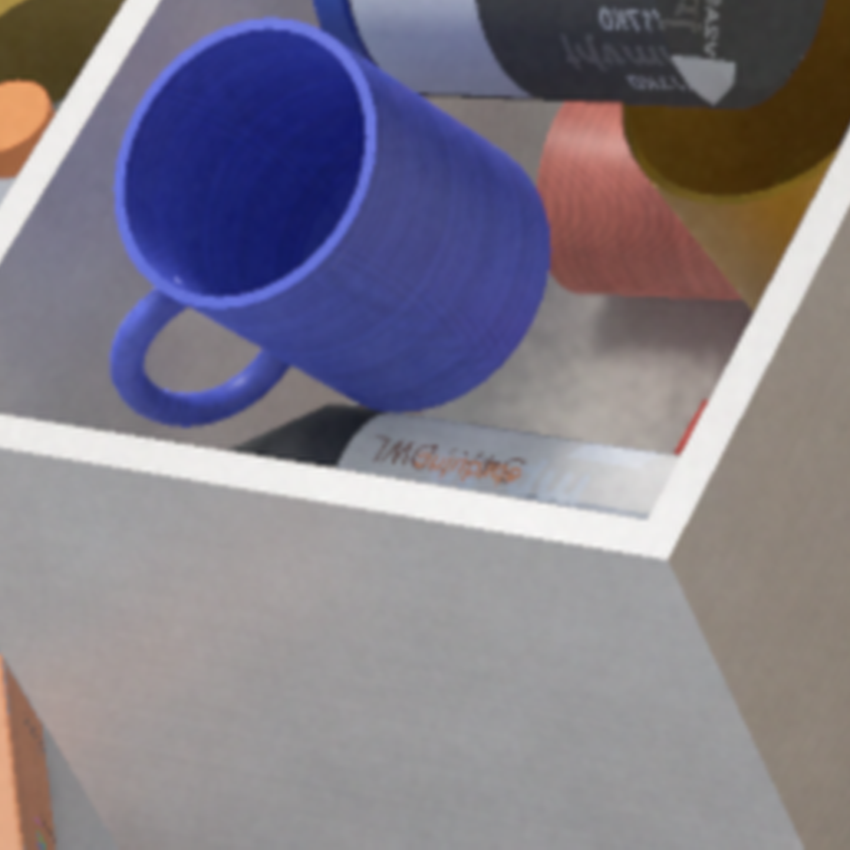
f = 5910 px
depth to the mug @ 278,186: 1.72 metres
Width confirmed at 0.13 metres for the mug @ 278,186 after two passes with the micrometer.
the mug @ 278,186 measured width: 0.13 metres
